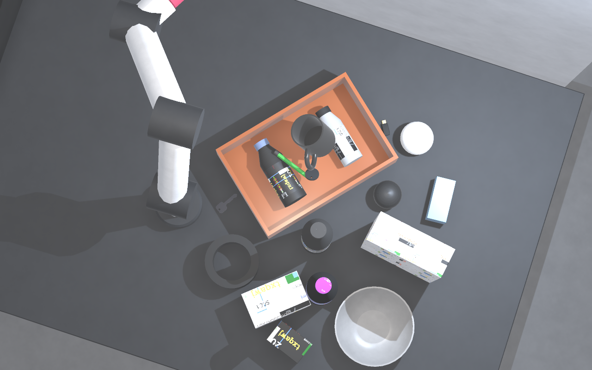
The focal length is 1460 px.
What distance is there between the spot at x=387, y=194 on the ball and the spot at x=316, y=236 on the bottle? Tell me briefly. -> I get 0.25 meters.
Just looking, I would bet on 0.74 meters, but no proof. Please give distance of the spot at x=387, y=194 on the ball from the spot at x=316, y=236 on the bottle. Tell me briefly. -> 0.25 meters
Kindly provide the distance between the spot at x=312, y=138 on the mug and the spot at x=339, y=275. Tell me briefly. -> Looks like 0.28 meters.
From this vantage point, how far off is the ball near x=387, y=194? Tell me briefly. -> The camera is 2.88 meters from the ball near x=387, y=194.
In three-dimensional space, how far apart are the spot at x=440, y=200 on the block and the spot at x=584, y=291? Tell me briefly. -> 0.99 meters or so.
